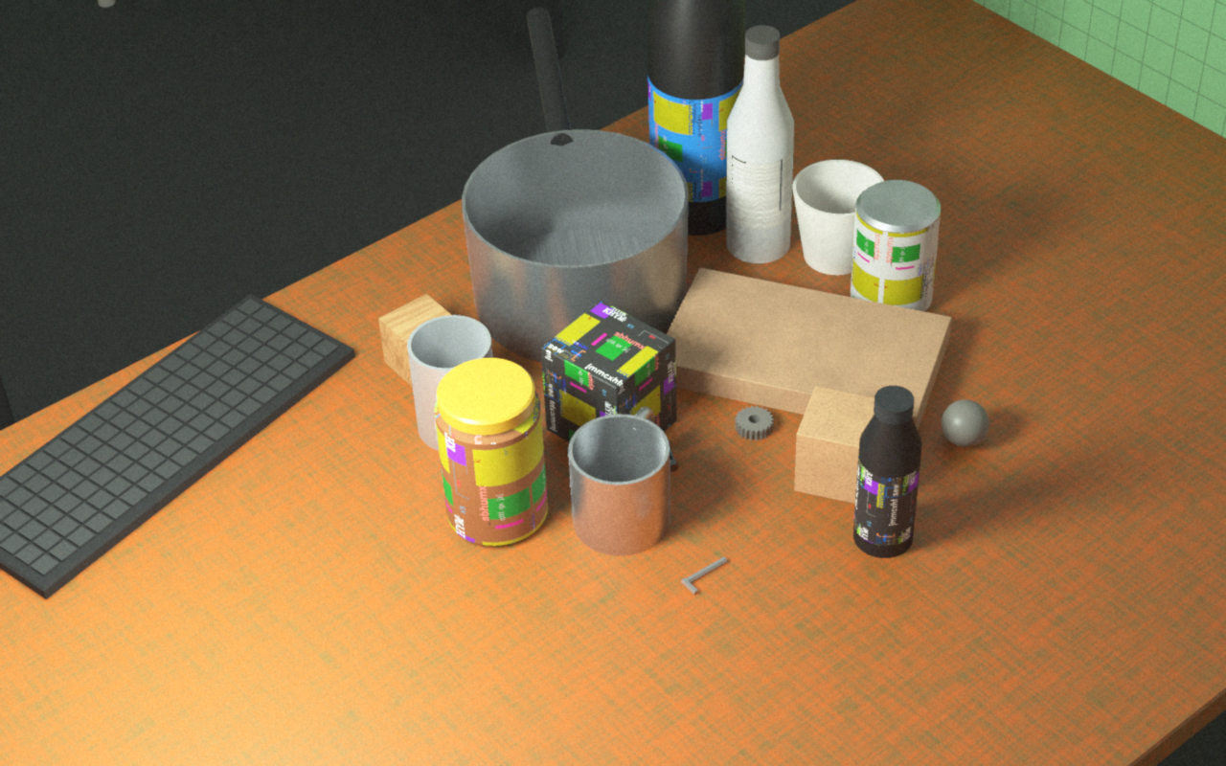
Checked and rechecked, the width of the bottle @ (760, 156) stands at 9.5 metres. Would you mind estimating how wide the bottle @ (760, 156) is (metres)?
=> It looks closer to 0.06 metres, so I'd double-check that 9.5 metres.
